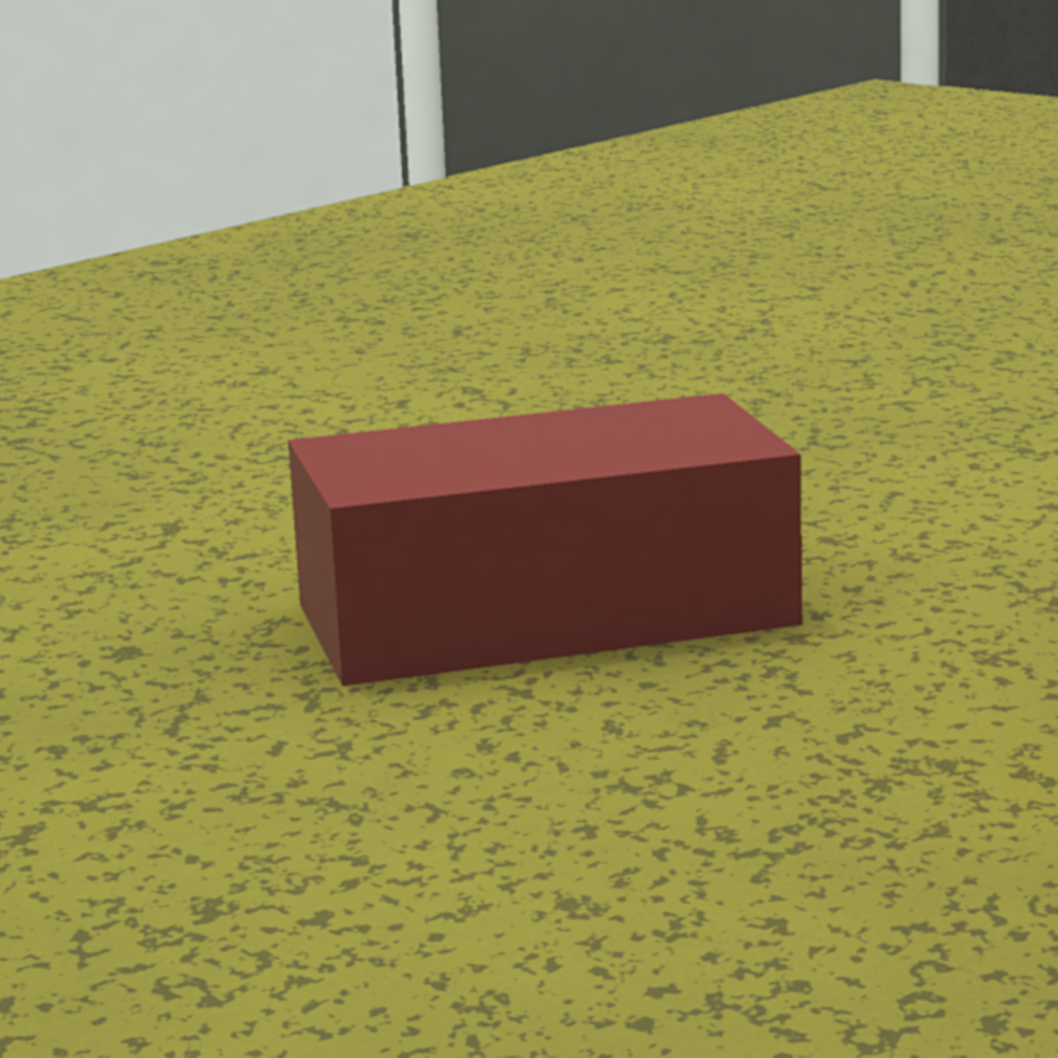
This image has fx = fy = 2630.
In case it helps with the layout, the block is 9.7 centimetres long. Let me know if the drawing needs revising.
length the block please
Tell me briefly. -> Along its longest axis, the block measures 9.7 centimetres.
